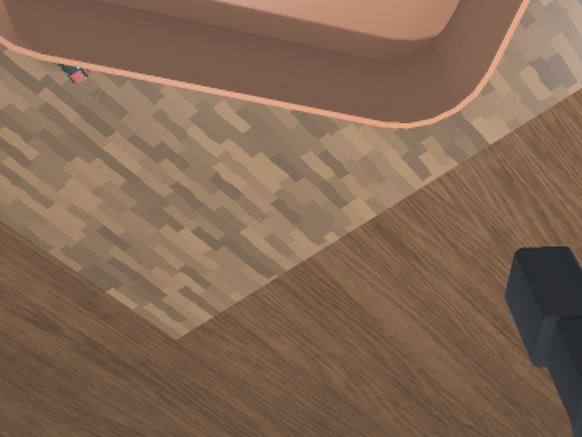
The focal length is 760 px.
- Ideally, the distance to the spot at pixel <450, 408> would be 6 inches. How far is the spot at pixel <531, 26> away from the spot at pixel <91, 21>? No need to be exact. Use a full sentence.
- From the spot at pixel <531, 26> to the spot at pixel <91, 21> it is 12 inches.
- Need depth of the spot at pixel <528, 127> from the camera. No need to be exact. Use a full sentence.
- Measured from the camera, the spot at pixel <528, 127> is 53 inches away.
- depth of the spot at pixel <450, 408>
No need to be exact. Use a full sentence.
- The camera sees the spot at pixel <450, 408> at a depth of 75 inches.
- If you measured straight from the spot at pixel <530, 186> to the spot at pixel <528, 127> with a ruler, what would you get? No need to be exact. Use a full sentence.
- A string stretched from the spot at pixel <530, 186> to the spot at pixel <528, 127> would measure 5 inches.
